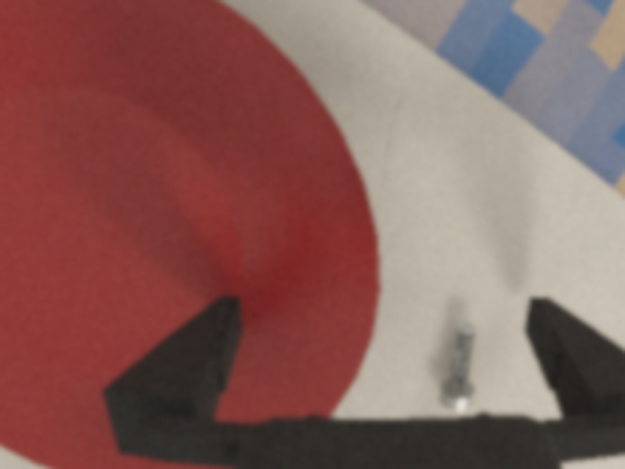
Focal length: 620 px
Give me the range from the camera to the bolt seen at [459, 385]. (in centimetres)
It's about 18.7 cm away.
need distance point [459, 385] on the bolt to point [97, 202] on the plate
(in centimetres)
Somewhere around 12.1 cm.
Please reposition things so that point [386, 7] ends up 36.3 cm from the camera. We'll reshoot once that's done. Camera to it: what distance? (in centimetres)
I'd say 15 cm.
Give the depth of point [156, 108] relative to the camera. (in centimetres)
Looks like 15.7 cm.
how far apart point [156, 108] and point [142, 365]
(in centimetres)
6.5 cm or so.
